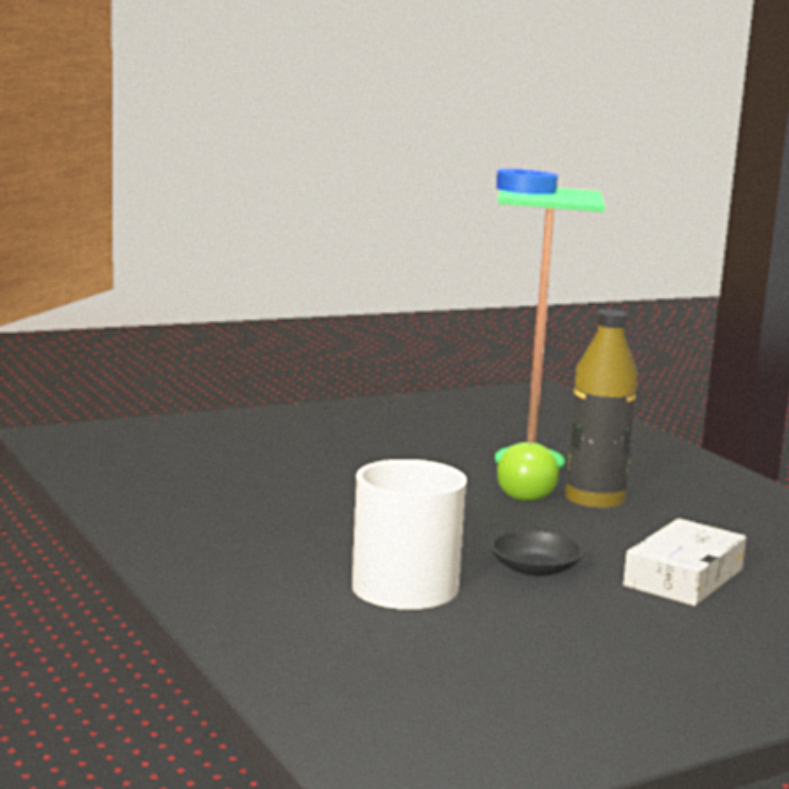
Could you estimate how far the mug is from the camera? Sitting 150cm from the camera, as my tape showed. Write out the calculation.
Distance from the camera = 150.0 cm, as given
Answer: 150.0 cm
